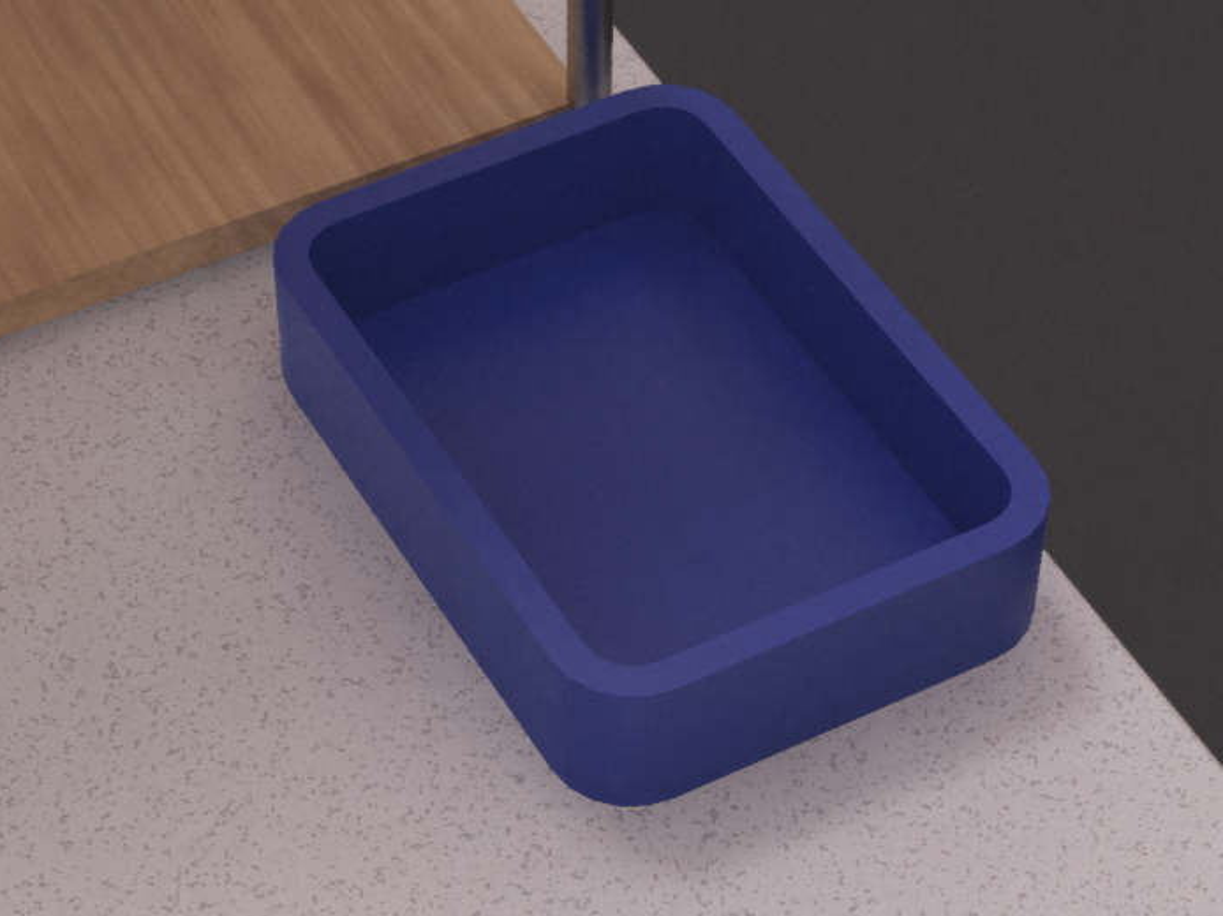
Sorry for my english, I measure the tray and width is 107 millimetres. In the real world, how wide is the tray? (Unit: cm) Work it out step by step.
Physical size ≈ 10.7 cm, as given
No estimate is needed, so the answer is 10.7 cm.
